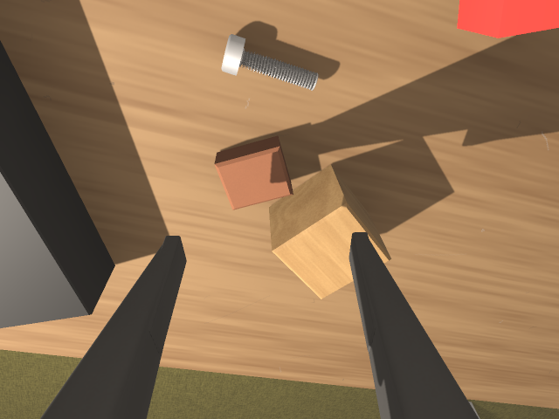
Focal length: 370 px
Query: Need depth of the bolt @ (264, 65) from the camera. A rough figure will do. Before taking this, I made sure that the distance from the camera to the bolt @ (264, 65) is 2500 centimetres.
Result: That 2500 centimetres doesn't fit this picture. I'd estimate 16 centimetres.
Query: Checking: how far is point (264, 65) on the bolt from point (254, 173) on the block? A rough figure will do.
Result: 5 centimetres.
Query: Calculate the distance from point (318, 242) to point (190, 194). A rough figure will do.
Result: 8 centimetres.
